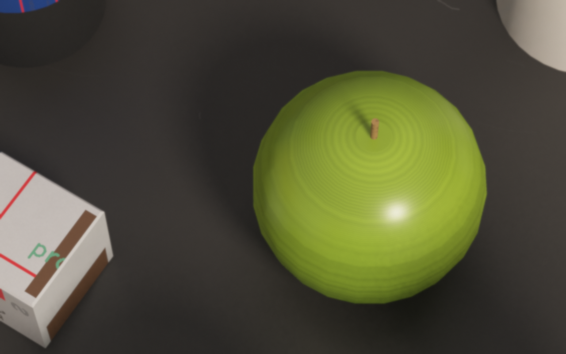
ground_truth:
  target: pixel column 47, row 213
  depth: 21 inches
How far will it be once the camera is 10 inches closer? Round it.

11 inches

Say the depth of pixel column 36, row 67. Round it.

23 inches

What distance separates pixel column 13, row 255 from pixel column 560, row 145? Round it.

7 inches

